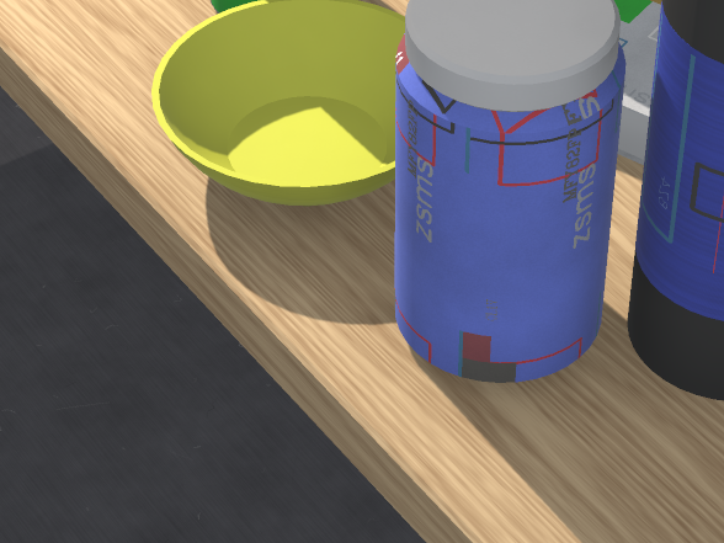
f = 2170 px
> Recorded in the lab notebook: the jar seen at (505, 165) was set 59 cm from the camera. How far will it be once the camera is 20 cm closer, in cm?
39 cm
